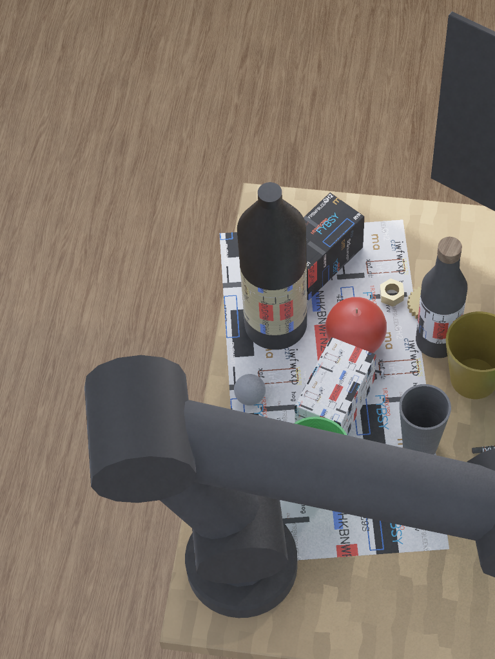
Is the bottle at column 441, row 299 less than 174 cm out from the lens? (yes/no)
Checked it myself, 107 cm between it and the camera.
Yes

